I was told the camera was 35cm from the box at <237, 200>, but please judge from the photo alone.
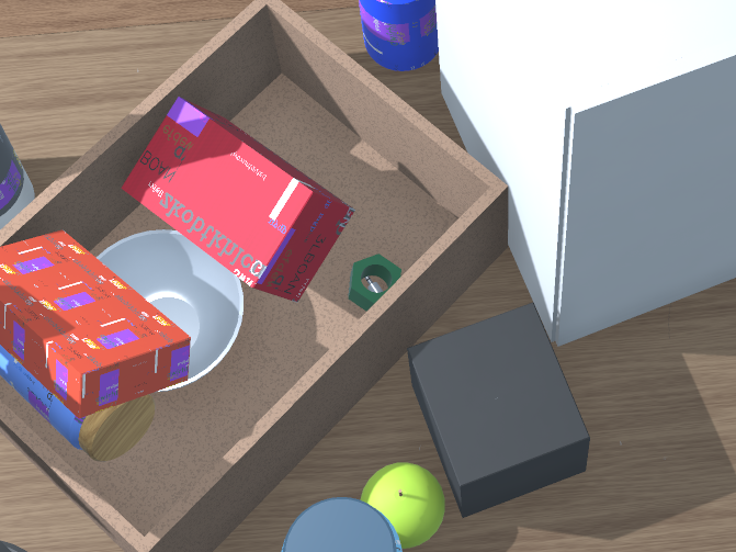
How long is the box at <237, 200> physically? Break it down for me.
Depth ≈ 149.5 cm
Endpoints: (150, 140), (322, 261)
Span in pixels = sqrt((322 - 150)^2 + (261 - 140)^2) = 210 px
Focal length ≈ 1920 px
Real span = depth * span in pixels / focal length = 149.5 * 210 / 1920 = 16.4 cm
